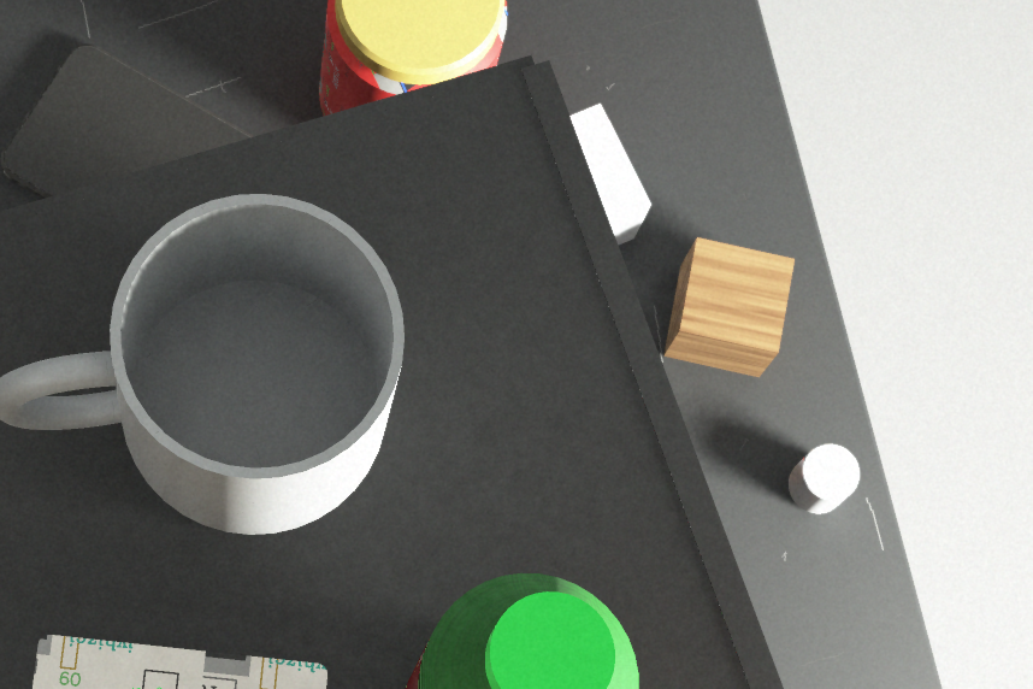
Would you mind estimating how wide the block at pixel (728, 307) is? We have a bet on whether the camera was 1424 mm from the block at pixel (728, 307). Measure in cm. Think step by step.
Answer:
Depth ≈ 111.7 cm
Endpoints: (675, 295), (783, 319)
Span in pixels = √((783 - 675)² + (319 - 295)²) = 111 px
Focal length ≈ 2650 px
True span = depth × span in pixels / focal length = 111.7 × 111 / 2650 = 4.7 cm
